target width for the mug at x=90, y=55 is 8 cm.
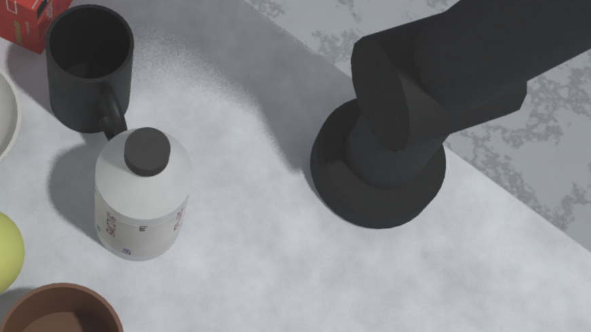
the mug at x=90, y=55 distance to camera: 84 cm.
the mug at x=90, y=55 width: 6 cm.
